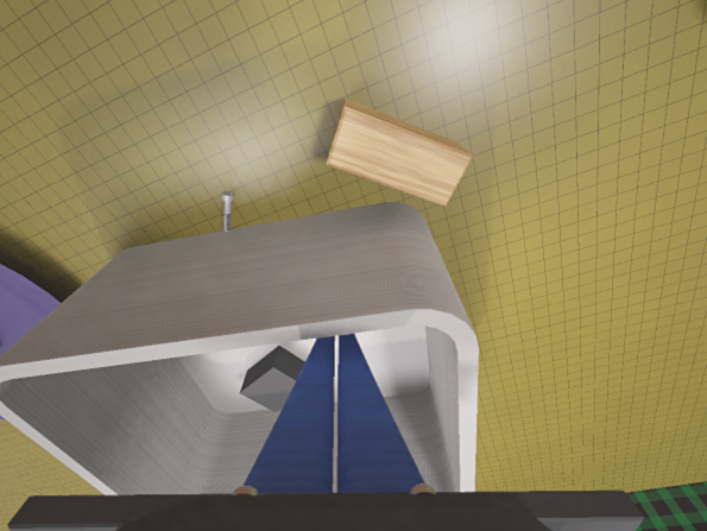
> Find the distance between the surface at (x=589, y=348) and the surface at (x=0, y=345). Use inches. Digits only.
16.7
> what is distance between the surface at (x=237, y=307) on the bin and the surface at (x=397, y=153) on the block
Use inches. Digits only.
3.5
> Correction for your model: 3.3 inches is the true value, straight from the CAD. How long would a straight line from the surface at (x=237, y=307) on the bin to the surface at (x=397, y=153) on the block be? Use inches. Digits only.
3.3
